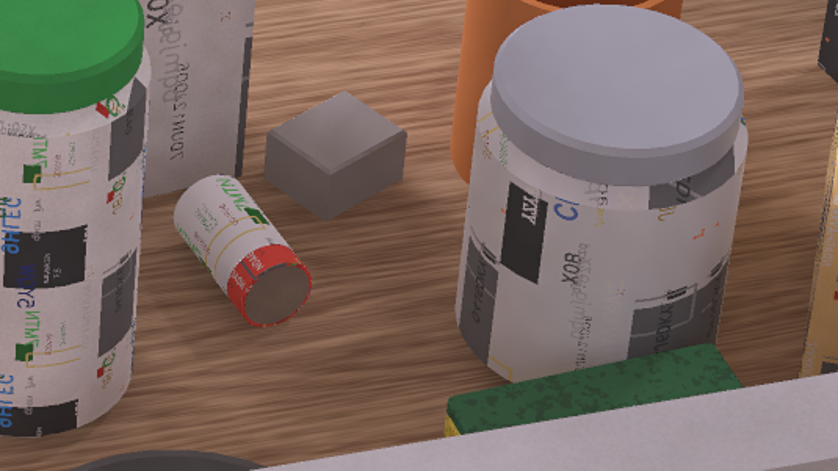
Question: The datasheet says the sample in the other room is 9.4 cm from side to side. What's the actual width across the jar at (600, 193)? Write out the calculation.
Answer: Distance ≈ 146.1 cm
Edges: (471, 182), (735, 213)
Size in the image = √((735 - 471)² + (213 - 182)²) = 266 px
Focal length ≈ 4630 px
Physical size = distance · size in the image / focal length = 146.1 · 266 / 4630 = 8.4 cm
